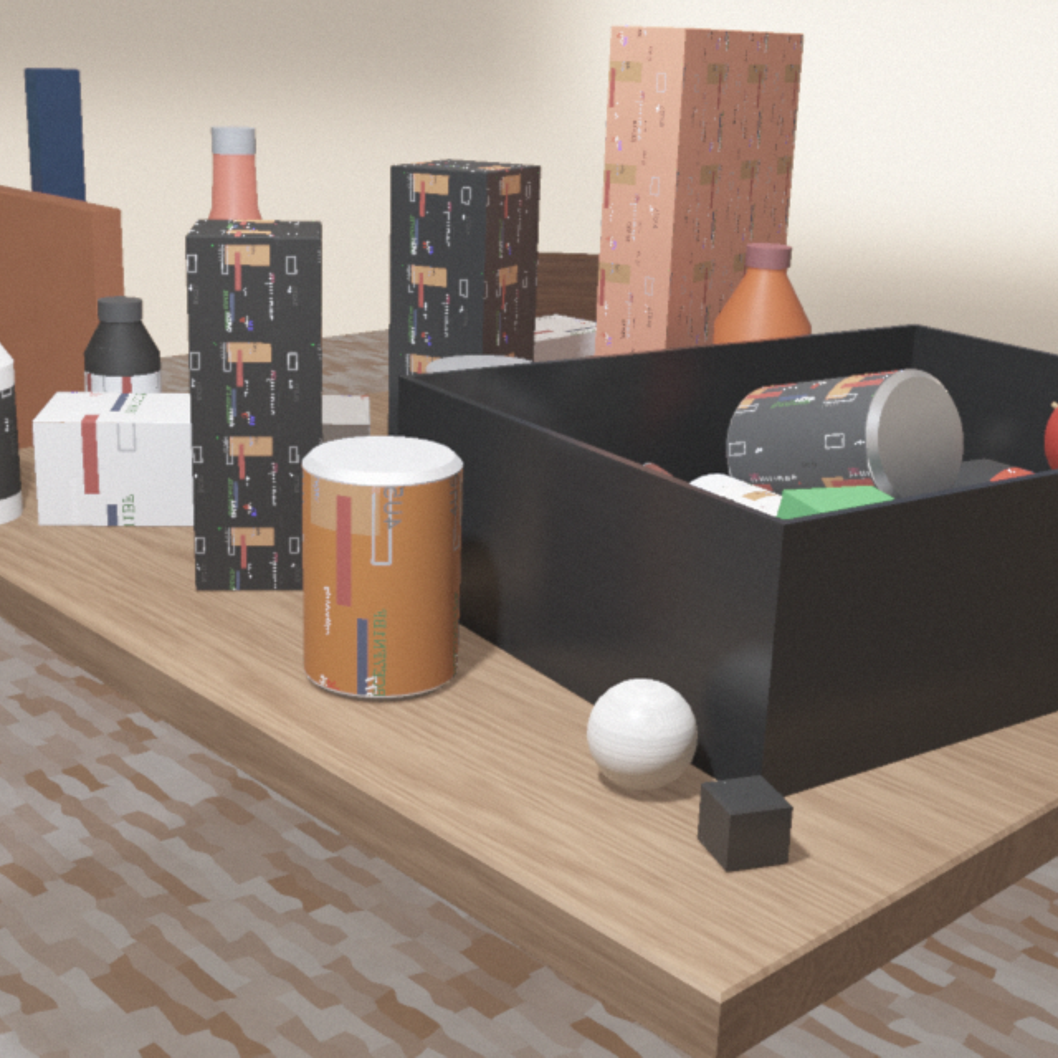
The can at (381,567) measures 7.1 centimetres across.
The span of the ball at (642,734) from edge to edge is 4.4 centimetres.
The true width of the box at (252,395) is 6.9 centimetres.
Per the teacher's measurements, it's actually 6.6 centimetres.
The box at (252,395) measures 6.6 centimetres across.
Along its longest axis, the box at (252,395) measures 19.2 centimetres.
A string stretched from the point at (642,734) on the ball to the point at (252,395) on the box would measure 30.4 centimetres.
